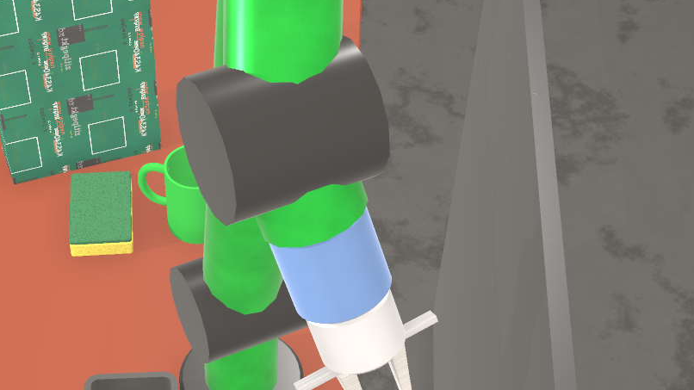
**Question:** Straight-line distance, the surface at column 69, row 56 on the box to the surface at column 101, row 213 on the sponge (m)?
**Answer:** About 0.19 meters.

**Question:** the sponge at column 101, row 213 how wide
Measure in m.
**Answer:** It's about 0.07 meters across.

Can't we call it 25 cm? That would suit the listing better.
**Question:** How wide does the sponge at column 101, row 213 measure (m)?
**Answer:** 0.07 meters

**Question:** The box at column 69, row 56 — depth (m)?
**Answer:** Estimated at 1.54 meters.

